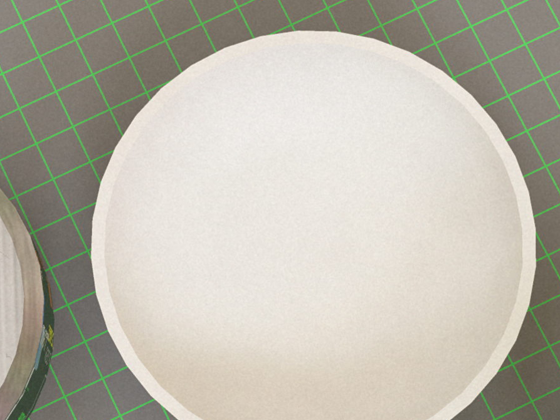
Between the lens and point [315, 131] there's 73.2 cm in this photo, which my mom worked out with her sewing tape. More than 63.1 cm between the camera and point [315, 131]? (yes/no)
yes

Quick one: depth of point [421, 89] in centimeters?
71.4

